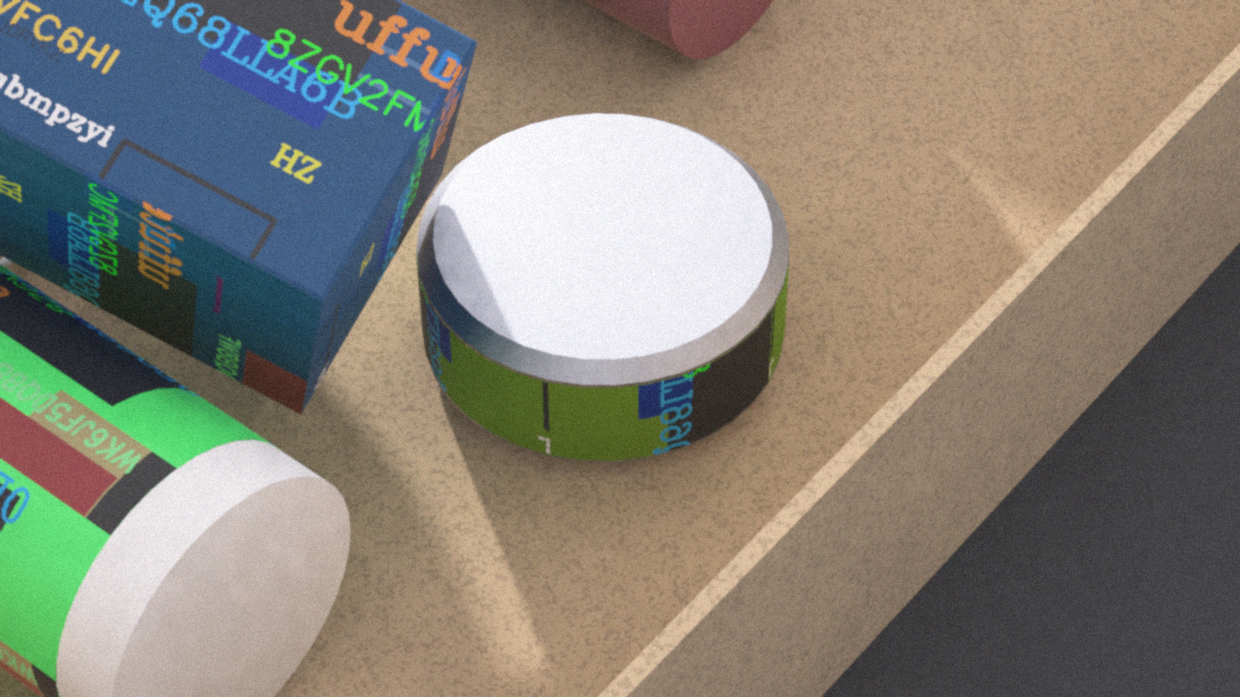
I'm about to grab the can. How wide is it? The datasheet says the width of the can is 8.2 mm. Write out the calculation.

8.2 mm can't be right, so I'll go by the picture.
Distance ≈ 65.5 cm
Edge pixels: (419, 288), (786, 288)
Span in pixels = 786 - 419 = 367 px
Focal length ≈ 2910 px
Actual span = distance * span in pixels / focal length = 65.5 * 367 / 2910 = 8.3 cm
